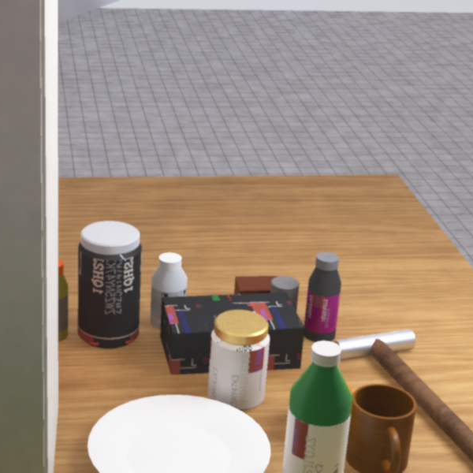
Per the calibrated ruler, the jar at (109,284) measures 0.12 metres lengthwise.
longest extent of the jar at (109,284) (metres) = 0.12
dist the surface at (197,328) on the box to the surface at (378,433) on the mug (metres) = 0.21
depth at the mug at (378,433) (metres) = 0.91
